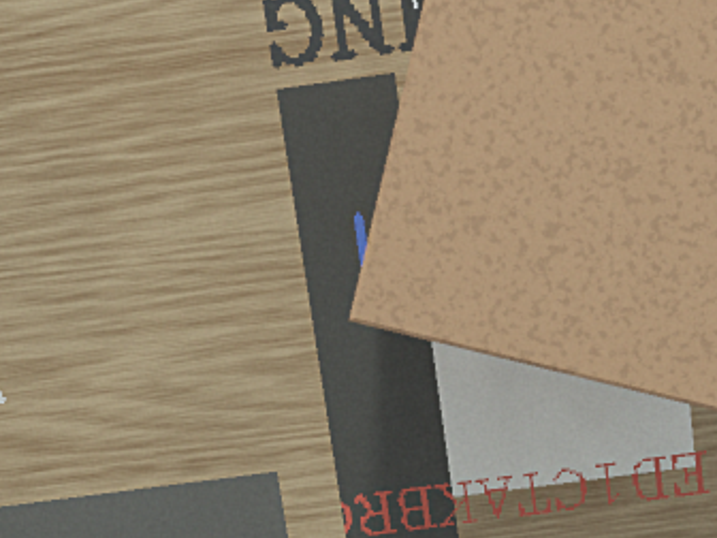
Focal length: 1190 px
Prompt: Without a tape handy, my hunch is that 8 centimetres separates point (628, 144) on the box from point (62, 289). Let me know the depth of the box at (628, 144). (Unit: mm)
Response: 180

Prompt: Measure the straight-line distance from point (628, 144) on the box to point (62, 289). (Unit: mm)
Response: 146

